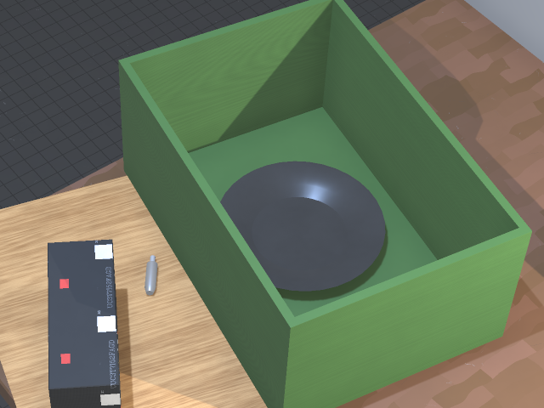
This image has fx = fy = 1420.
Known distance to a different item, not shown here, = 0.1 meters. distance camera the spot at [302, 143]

1.64 meters.

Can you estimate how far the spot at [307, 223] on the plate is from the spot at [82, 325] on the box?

0.32 meters.

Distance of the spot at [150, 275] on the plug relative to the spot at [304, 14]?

0.33 meters.

